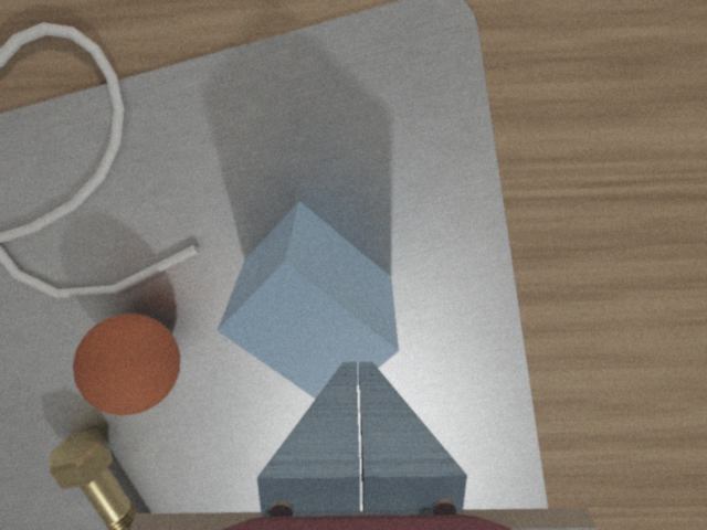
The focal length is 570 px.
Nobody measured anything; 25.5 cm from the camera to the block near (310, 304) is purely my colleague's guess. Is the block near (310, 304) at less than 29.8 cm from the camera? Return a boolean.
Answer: True
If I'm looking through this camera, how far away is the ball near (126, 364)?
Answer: 22.2 cm.
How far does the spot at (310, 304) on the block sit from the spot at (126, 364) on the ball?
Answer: 8.6 cm.
